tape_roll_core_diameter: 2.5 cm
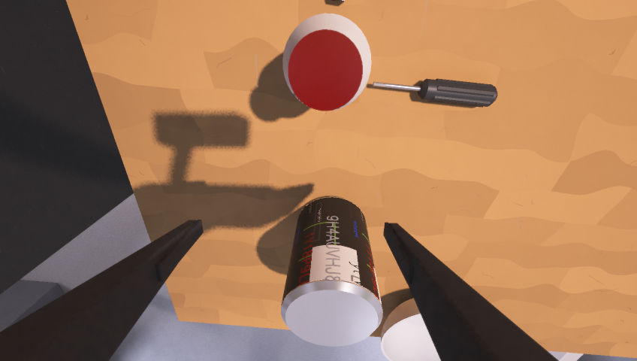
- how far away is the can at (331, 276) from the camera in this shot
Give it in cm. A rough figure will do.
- 17 cm
